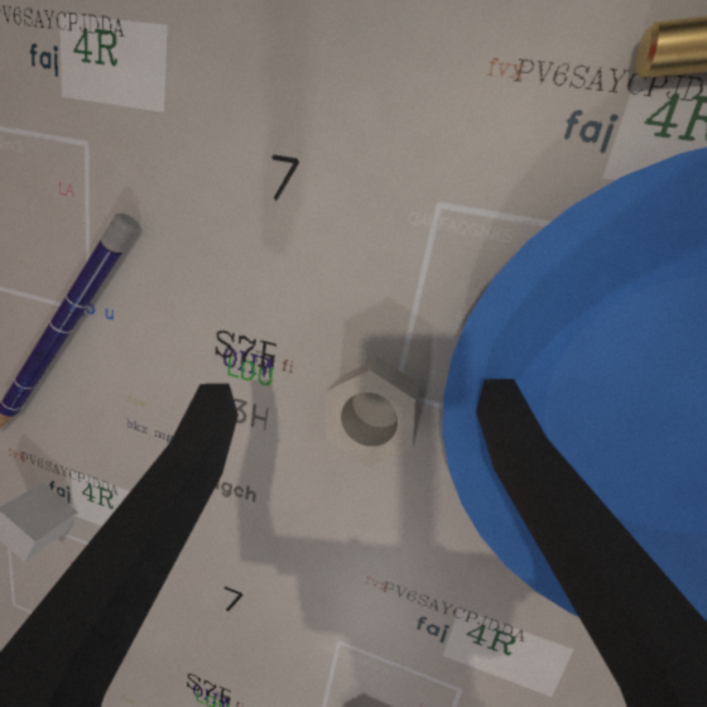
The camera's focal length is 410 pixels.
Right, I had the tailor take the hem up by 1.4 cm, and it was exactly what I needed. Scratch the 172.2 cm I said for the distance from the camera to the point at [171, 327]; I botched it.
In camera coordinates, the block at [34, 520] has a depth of 20.8 cm.
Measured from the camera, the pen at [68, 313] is 18.1 cm away.
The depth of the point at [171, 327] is 17.9 cm.
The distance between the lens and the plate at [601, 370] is 13.7 cm.
